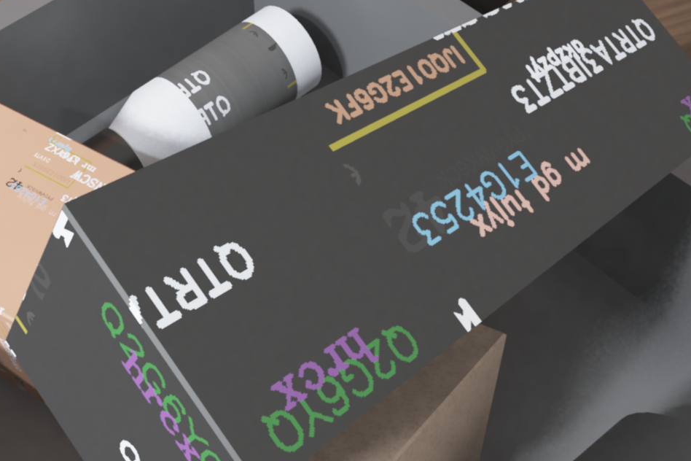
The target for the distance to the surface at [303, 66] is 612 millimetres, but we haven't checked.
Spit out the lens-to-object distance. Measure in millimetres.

405 millimetres.

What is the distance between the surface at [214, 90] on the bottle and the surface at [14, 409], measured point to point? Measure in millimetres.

148 millimetres.

